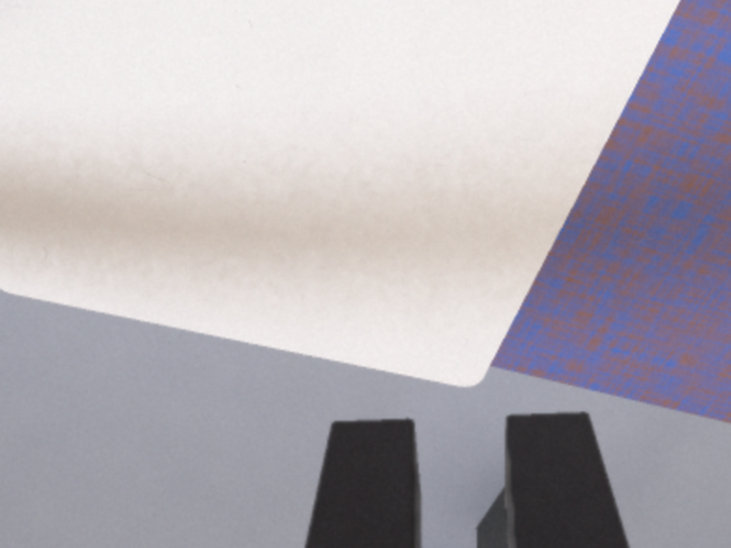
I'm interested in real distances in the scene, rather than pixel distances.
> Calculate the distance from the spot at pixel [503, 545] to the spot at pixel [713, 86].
approx 179.8 centimeters
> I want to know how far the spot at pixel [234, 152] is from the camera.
Its depth is about 40.2 centimeters.
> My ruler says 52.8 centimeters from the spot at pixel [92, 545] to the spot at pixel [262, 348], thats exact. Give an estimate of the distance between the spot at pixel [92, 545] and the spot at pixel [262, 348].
I get 52.8 centimeters.
